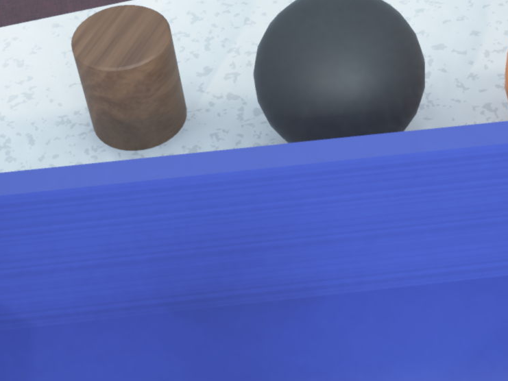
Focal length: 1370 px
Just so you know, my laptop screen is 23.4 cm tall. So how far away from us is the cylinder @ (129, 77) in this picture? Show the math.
Physical span ≈ 3.9 cm
Opposite edges: (83, 89), (177, 65)
Span in the image = √((177 - 83)² + (89 - 65)²) = 97 px
Distance = focal length × physical span / span in the image = 1370 × 3.9 / 97 = 55.1 cm
